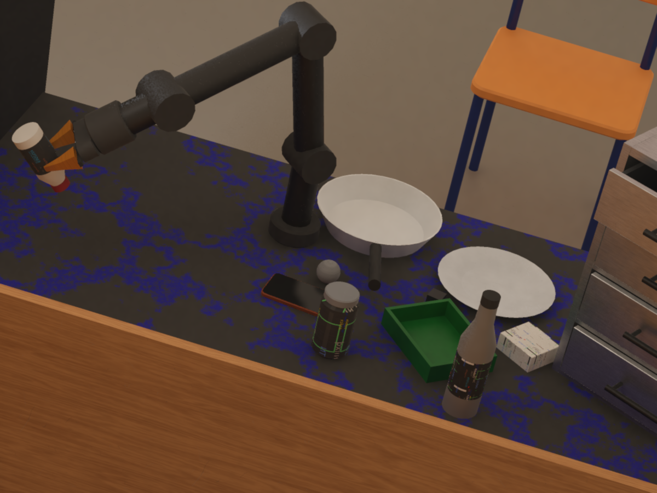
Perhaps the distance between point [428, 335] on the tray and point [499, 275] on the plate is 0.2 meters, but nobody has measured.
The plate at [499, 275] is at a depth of 3.2 meters.
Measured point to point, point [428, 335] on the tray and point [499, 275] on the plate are 0.3 meters apart.
